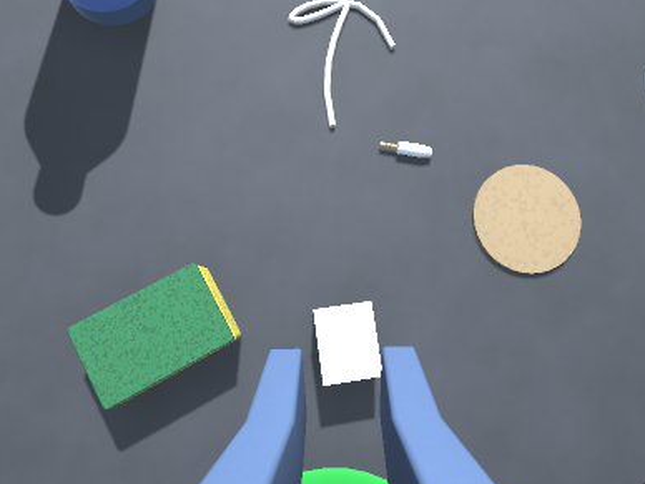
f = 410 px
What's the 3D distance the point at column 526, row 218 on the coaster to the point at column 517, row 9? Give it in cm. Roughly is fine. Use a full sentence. Between the point at column 526, row 218 on the coaster and the point at column 517, row 9, the distance is 18cm.
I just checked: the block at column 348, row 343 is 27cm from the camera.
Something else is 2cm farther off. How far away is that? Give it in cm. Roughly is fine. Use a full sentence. Going by the figure you gave, it's 29cm.
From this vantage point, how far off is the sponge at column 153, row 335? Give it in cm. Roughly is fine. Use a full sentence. Seen from the camera, the sponge at column 153, row 335 lies at a depth of 27cm.
